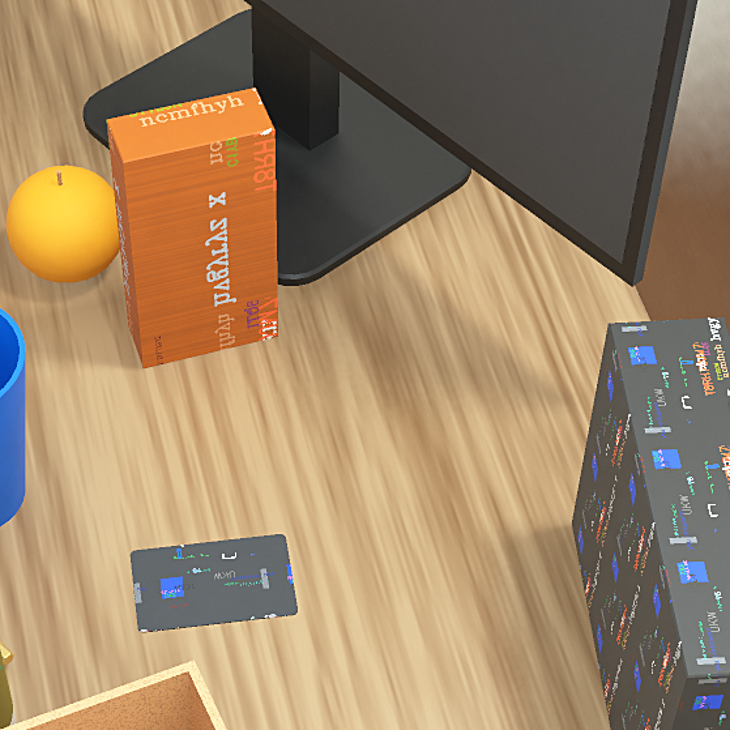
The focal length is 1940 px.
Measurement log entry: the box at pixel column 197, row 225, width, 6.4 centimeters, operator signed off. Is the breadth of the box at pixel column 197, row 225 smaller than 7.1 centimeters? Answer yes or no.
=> yes
